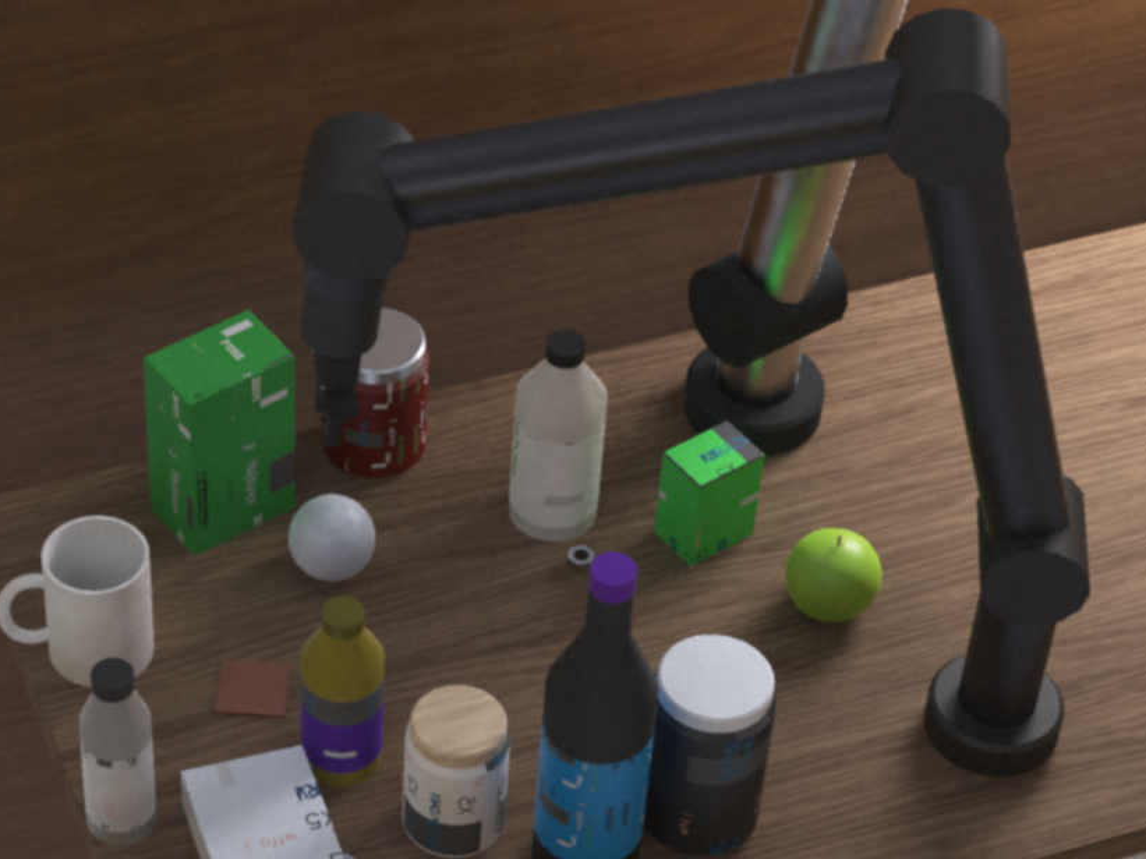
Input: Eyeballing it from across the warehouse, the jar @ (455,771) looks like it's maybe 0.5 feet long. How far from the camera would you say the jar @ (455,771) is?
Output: 7.3 feet.
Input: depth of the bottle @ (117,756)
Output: 7.3 feet.
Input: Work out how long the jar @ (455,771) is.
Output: 0.4 feet.
